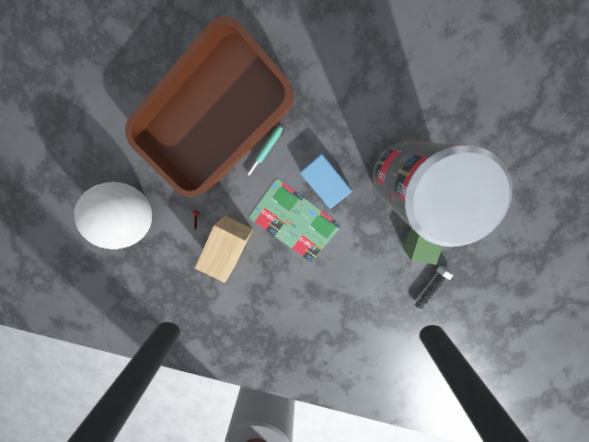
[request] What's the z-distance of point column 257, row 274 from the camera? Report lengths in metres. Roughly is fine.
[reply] 0.35m.
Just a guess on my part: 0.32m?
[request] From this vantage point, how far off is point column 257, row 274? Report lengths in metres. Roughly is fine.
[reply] 0.35m.
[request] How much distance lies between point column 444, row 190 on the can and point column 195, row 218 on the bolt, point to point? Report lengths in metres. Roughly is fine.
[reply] 0.25m.
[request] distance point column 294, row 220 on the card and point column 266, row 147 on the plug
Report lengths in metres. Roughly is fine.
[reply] 0.08m.
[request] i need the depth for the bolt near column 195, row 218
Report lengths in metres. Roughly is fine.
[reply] 0.33m.
